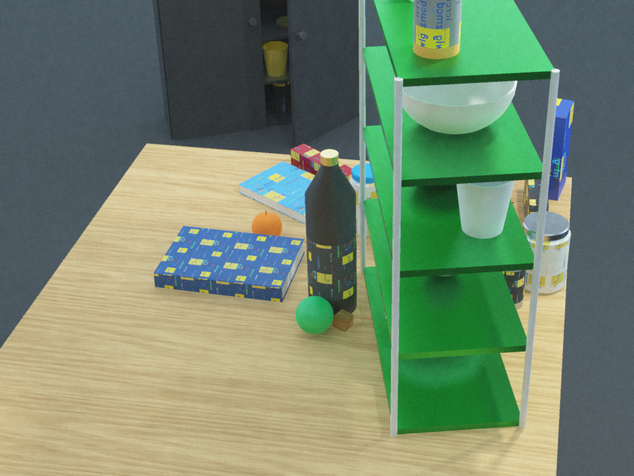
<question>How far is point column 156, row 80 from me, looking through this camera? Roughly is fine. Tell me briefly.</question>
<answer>4.4 m, roughly.</answer>
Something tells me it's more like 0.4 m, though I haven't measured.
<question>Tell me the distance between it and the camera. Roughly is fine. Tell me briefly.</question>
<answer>4.4 m.</answer>
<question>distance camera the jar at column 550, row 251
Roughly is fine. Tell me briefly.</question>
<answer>Looks like 2 m.</answer>
